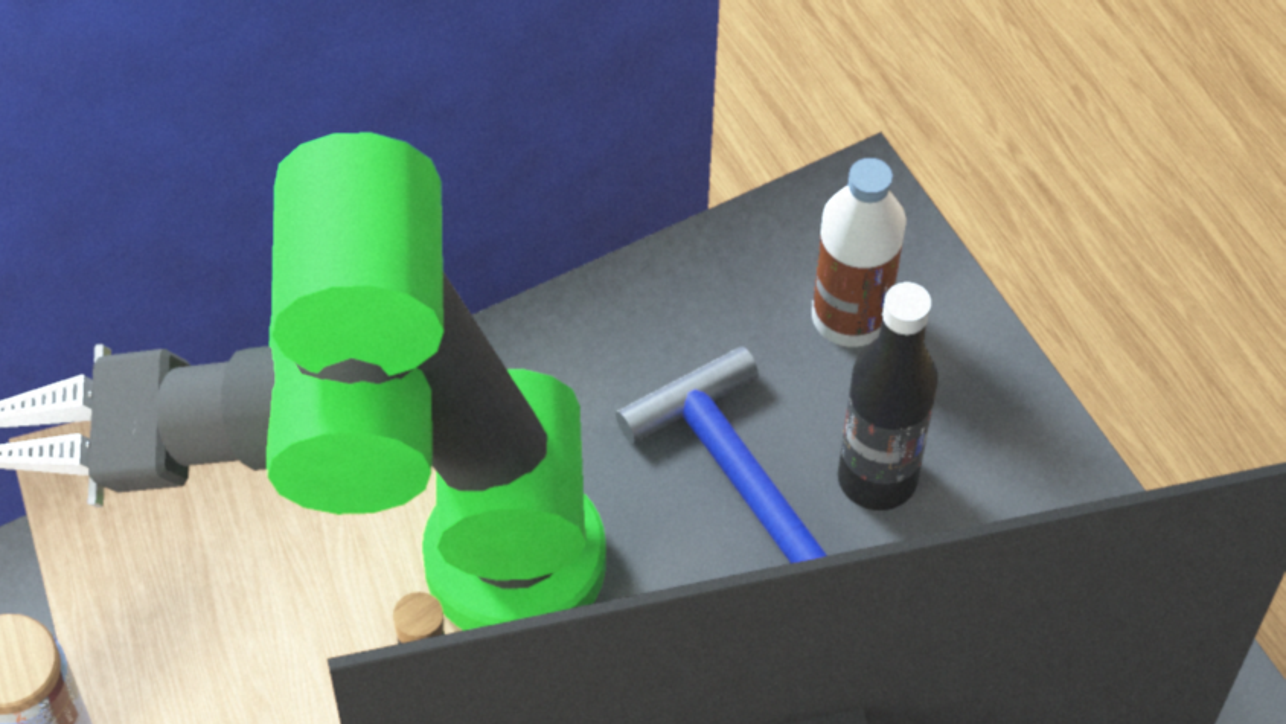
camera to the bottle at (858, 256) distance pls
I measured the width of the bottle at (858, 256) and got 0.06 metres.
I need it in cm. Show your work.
Actual span = 6.0 cm, as given
Endpoints: (820, 246), (899, 257)
Span in the image = √((899 - 820)² + (257 - 246)²) = 80 px
Focal length ≈ 2700 px
Depth = focal length · actual span / span in the image = 2700 · 6.0 / 80 = 202.5 cm
